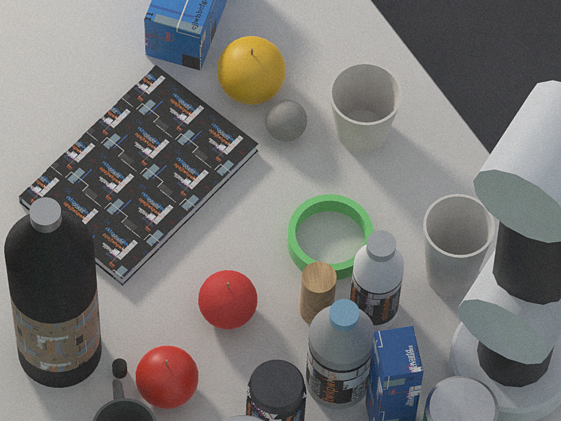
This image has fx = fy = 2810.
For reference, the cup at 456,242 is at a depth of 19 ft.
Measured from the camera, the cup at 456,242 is 19 ft away.
